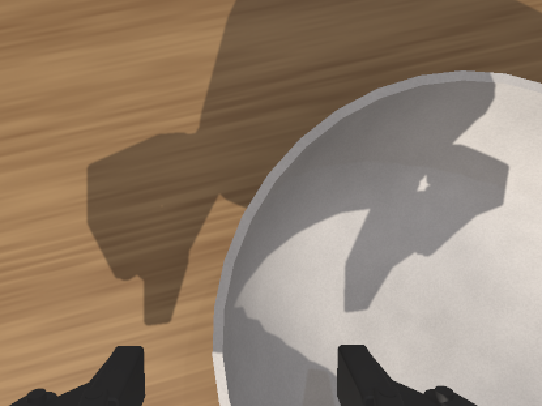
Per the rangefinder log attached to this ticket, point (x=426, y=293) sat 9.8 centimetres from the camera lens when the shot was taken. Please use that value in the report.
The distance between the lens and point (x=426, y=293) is 9.8 centimetres.
